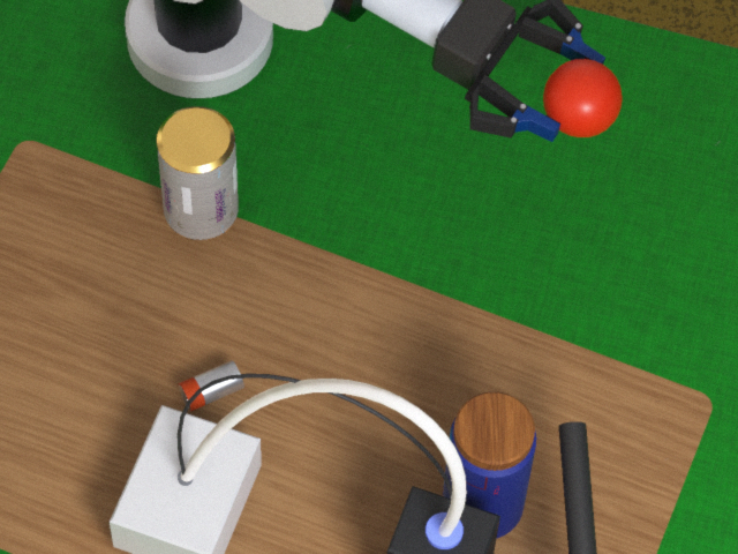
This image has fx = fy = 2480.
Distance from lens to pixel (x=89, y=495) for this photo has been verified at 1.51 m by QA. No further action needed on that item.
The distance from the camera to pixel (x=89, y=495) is 1.51 m.
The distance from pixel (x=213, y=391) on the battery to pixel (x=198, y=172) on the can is 0.13 m.
